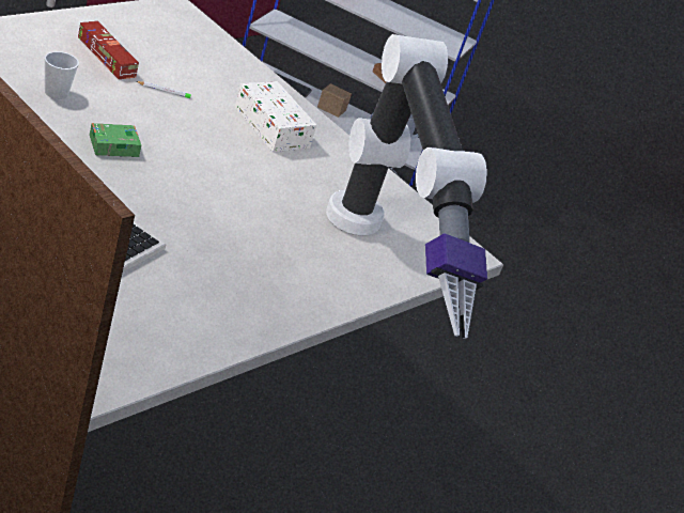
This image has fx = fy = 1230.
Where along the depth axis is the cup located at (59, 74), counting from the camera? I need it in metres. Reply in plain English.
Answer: Somewhere near 2.46 m.
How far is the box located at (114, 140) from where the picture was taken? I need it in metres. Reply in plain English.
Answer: It's 2.39 m away.
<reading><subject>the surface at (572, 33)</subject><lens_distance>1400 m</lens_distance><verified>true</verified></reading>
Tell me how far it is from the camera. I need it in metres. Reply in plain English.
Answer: 1400 m can't be right. It looks like about 5.3 m.
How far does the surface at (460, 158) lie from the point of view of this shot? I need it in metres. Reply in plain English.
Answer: Estimated at 2.06 m.
